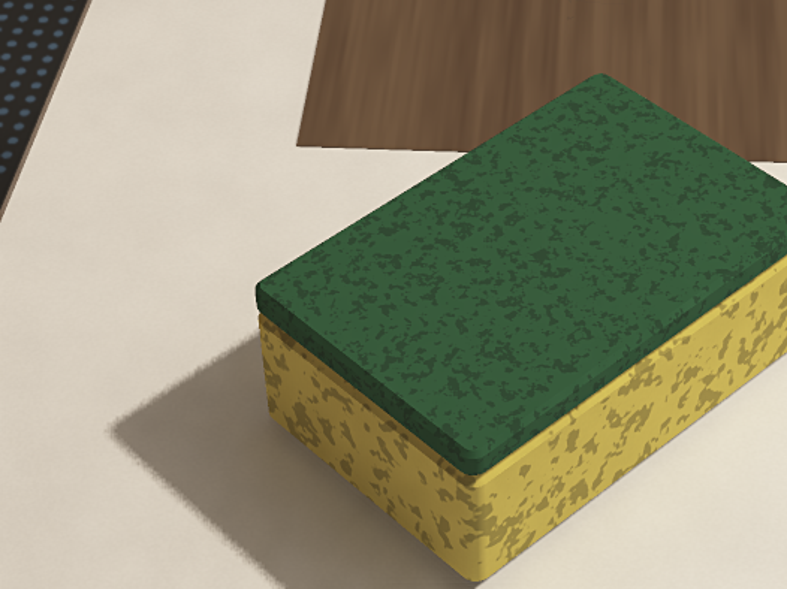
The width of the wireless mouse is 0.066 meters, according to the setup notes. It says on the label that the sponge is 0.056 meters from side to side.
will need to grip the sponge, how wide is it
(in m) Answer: 0.056 meters
